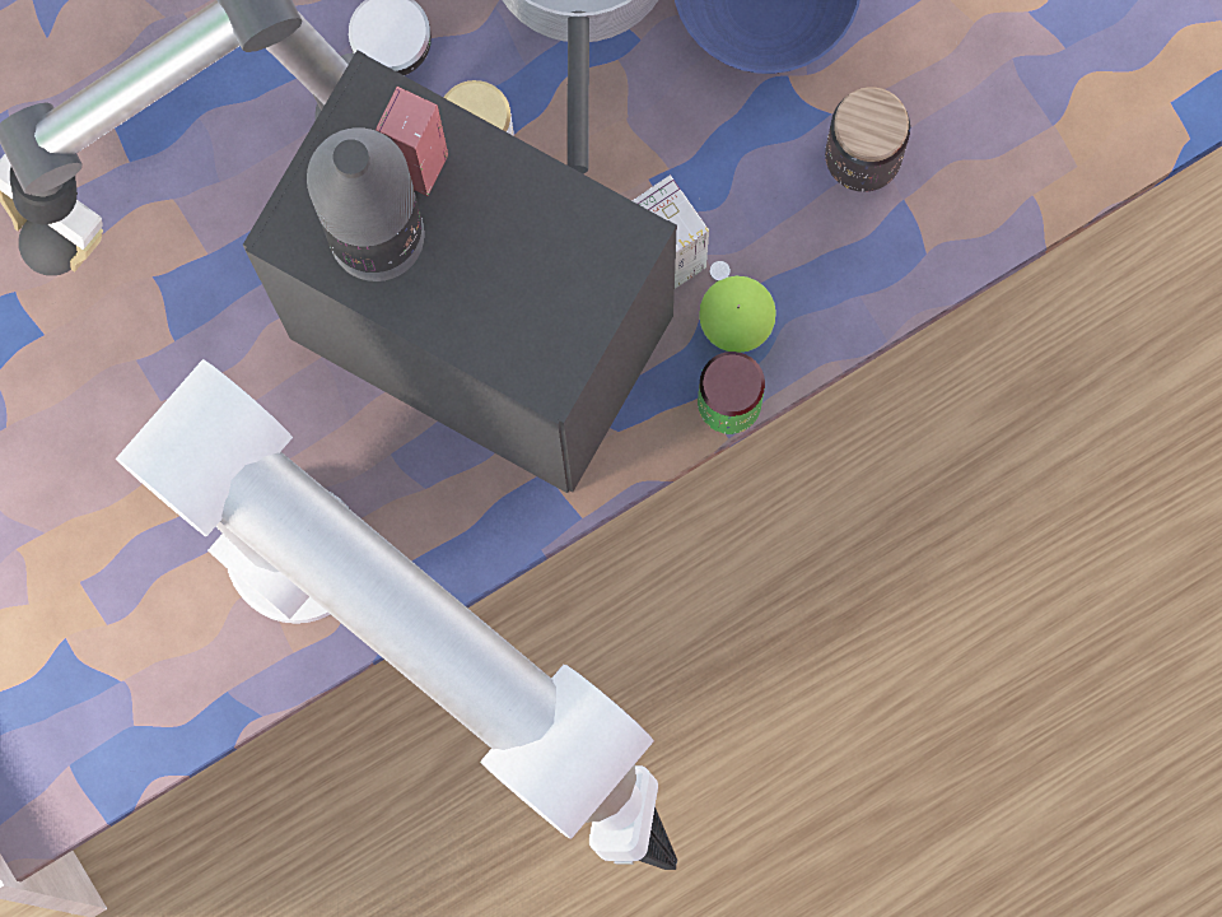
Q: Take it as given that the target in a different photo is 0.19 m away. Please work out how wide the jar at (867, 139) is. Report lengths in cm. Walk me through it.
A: Depth: about 377.6 cm
Edges: (830, 130), (905, 149)
Span in the image = sqrt((905 - 830)^2 + (149 - 130)^2) = 77 px
Focal length: about 3750 px
Real span = depth * span in the image / focal length = 377.6 * 77 / 3750 = 7.8 cm
